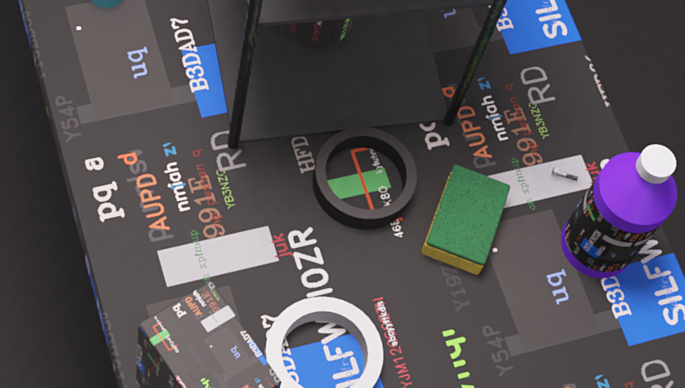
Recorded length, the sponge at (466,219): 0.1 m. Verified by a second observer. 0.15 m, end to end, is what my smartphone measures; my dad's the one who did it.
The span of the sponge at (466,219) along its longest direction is 0.1 m.
